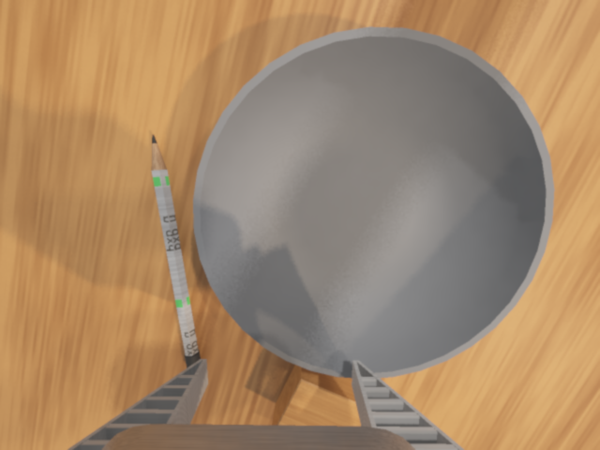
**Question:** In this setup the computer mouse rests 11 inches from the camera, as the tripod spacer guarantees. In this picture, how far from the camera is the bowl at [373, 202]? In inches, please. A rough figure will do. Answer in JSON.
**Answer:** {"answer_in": 5}

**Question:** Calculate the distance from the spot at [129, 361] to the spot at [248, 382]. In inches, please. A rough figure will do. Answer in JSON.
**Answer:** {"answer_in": 3}

